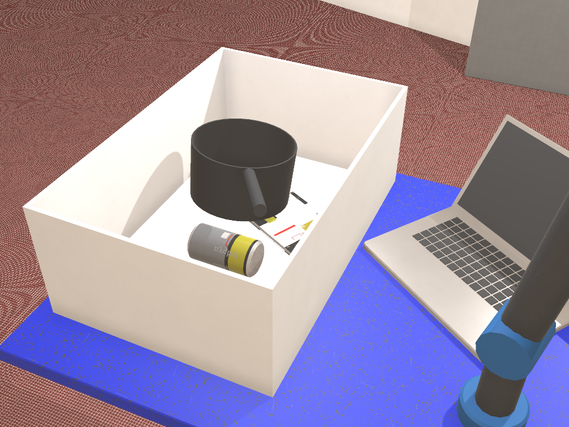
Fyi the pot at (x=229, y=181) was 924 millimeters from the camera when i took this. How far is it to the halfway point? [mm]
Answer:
462 millimeters.
